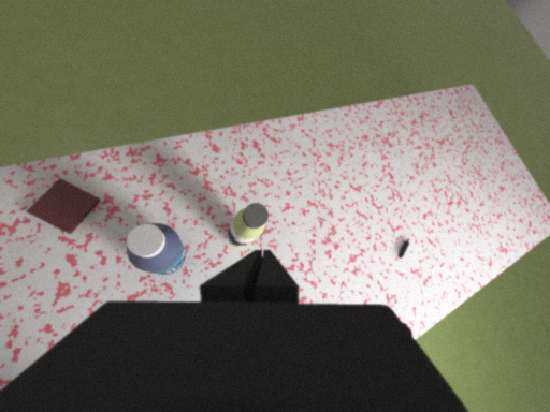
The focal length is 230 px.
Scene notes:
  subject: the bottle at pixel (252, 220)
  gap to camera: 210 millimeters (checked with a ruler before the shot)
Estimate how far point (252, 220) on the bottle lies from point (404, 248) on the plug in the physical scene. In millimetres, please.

About 280 millimeters

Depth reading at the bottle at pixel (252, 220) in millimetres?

210 millimeters

